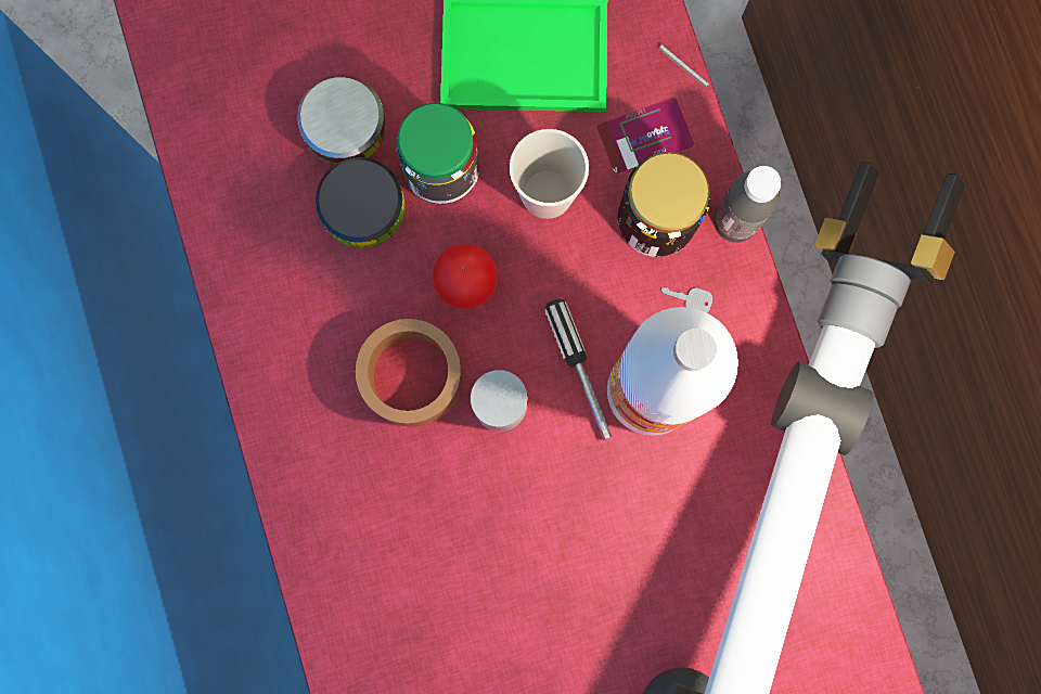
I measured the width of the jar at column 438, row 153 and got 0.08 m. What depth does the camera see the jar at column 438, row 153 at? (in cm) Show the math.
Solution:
Actual size = 8.0 cm (from the question)
Edge pixels: (401, 165), (475, 141)
Size in pixels = √((475 - 401)² + (165 - 141)²) = 78 px
Focal length ≈ 1230 px
Distance = focal length · actual size / size in pixels = 1230 · 8.0 / 78 = 126.2 cm
